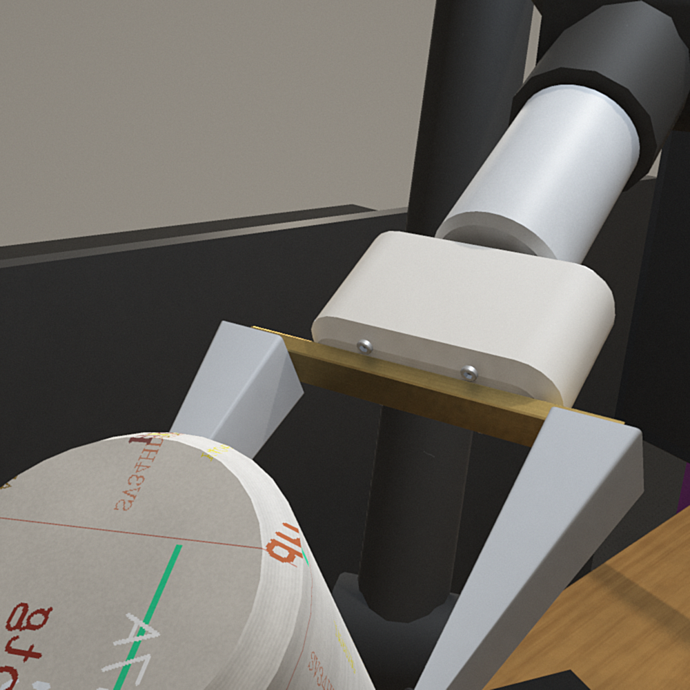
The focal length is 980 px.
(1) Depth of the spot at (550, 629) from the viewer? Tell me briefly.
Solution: About 89.2 cm from the camera.
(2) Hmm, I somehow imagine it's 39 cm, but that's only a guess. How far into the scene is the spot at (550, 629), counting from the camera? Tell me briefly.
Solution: Somewhere near 89.2 cm.
